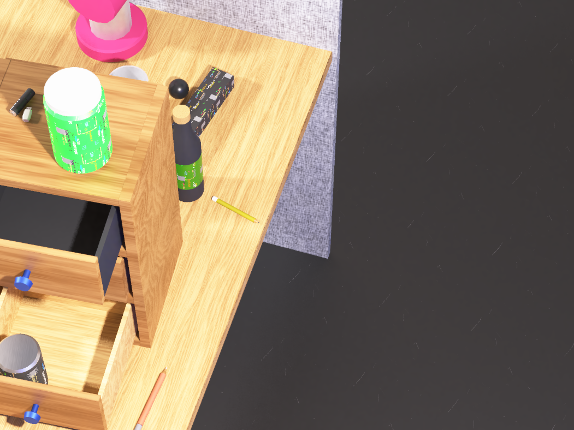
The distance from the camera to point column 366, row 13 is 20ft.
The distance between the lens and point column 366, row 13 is 20ft.
